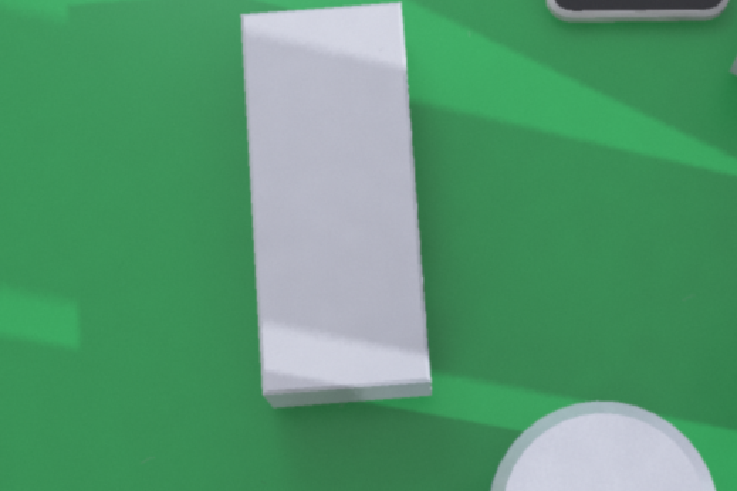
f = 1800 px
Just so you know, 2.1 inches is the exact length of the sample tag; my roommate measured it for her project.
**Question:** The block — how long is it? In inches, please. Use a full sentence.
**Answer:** The true length of the block, not its pixel size, is 5 inches.

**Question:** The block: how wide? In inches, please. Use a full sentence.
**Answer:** The block has a width of 2 inches.

